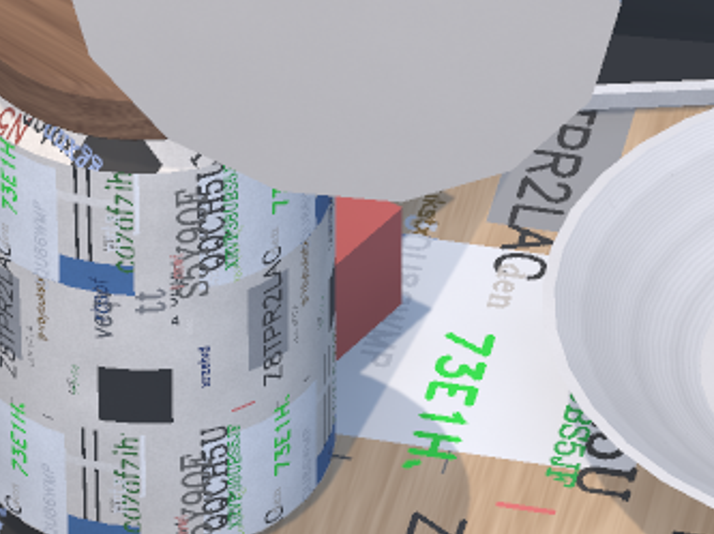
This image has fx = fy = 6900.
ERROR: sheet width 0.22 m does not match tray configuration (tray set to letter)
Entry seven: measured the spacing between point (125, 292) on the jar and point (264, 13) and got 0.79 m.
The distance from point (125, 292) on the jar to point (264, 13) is 0.79 m.
